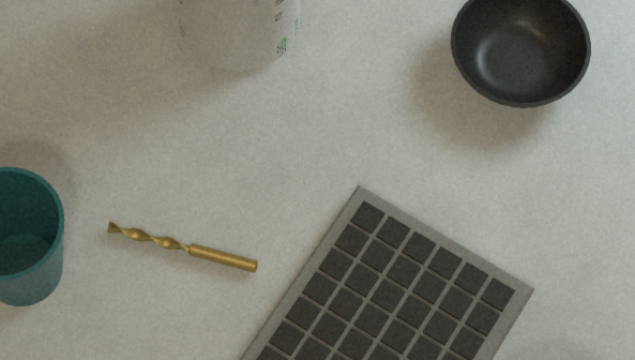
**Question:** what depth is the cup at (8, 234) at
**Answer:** about 39 inches

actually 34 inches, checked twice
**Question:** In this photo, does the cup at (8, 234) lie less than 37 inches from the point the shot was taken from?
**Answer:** yes

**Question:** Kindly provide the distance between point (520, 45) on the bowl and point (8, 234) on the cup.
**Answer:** about 13 inches

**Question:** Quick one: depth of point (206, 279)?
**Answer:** about 34 inches

